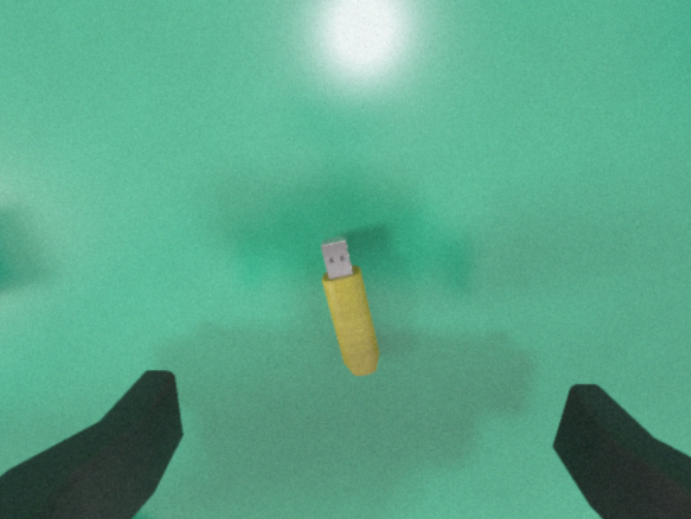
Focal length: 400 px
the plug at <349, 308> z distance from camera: 5.2 inches.
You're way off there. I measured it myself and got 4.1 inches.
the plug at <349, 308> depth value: 4.1 inches.
